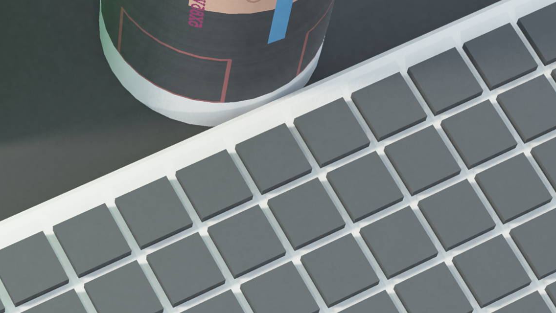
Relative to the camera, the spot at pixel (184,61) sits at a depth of 57.6 centimetres.
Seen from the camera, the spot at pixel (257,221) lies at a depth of 57.7 centimetres.
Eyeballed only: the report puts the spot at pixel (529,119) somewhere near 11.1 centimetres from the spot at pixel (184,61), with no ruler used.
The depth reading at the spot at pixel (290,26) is 56.5 centimetres.
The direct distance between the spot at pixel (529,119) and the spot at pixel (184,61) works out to 10.3 centimetres.
